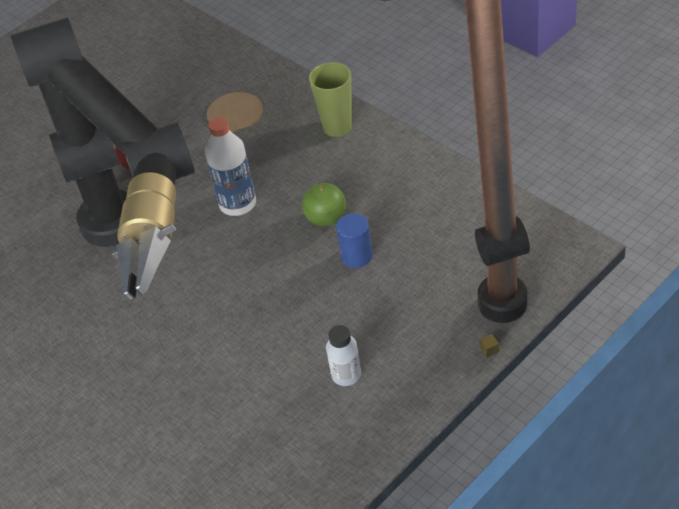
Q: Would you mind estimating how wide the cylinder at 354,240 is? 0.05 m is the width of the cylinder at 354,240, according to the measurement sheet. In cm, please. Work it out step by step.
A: Actual size = 5.0 cm (as stated)
There's nothing to calculate: the width is 5.0 cm.
